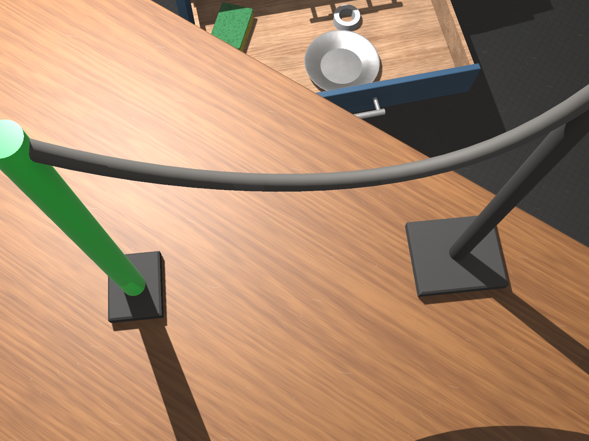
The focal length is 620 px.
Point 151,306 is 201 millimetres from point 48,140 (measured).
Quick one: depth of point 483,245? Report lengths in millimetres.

556 mm

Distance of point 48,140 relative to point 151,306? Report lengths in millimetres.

201 mm

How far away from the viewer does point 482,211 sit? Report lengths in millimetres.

462 mm

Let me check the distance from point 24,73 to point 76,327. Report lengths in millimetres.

268 mm

